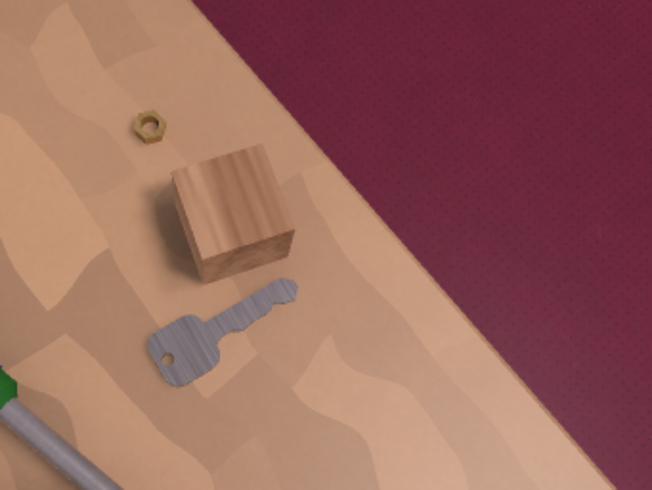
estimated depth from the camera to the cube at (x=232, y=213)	267 mm.
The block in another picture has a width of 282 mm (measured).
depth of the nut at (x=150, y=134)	297 mm.
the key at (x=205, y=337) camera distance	281 mm.
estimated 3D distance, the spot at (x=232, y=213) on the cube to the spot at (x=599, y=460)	740 mm.
